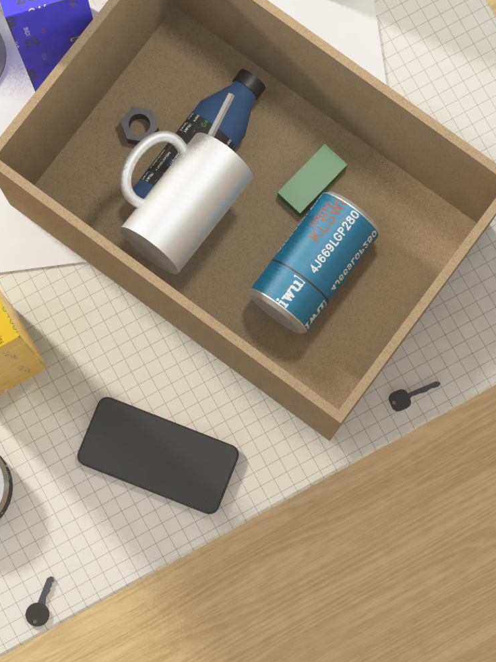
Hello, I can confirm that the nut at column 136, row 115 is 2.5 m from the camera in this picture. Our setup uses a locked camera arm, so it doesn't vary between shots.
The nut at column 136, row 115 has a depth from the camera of 2.5 m.
